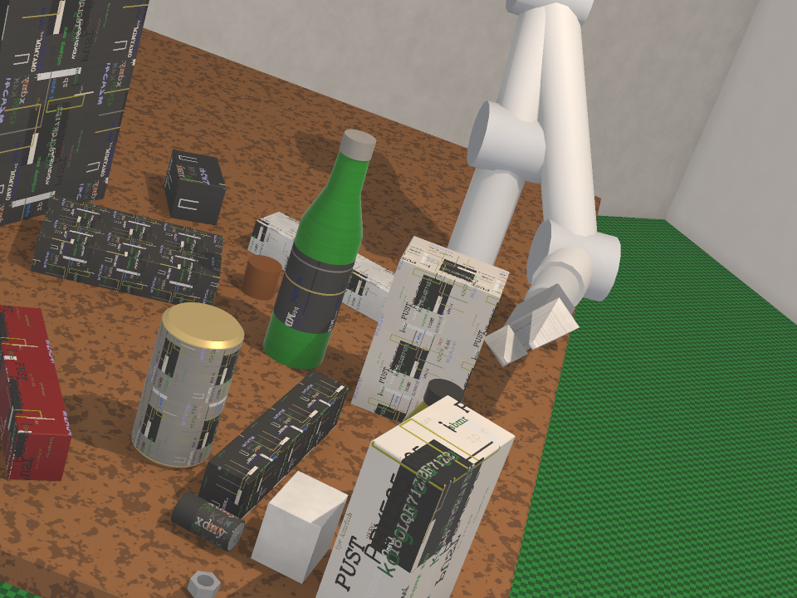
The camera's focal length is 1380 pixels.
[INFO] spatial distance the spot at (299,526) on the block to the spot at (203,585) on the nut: 0.08 meters
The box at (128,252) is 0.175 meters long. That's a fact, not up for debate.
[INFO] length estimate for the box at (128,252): 0.175 meters
